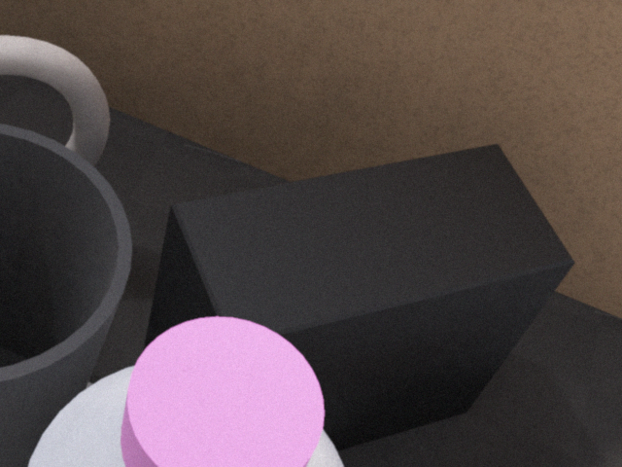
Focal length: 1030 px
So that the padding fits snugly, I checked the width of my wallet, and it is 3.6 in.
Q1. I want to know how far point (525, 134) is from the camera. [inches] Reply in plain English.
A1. Estimated at 12.2 in.

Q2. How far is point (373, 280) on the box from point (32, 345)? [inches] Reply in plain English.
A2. ~4.2 in

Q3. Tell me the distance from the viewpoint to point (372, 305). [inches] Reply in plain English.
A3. About 9.2 in from the camera.

